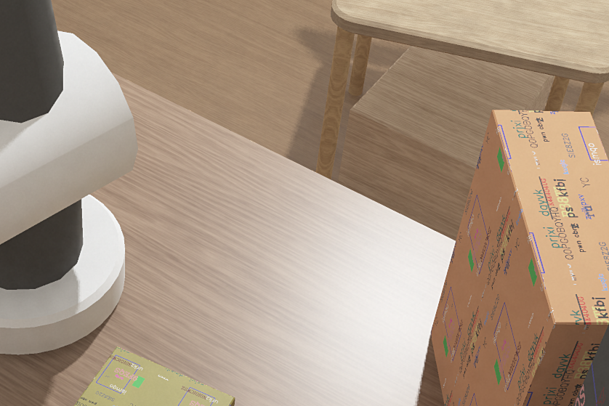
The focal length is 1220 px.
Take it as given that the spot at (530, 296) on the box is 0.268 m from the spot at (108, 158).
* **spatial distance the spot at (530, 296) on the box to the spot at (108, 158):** 0.268 m
